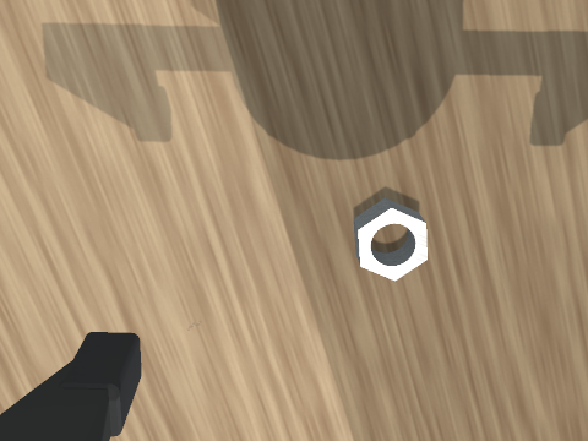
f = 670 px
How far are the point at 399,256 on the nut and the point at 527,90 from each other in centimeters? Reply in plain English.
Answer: Around 5.9 cm.
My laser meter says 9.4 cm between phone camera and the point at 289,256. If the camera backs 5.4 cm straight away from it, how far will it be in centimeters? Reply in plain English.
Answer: That would be 14.8 cm.
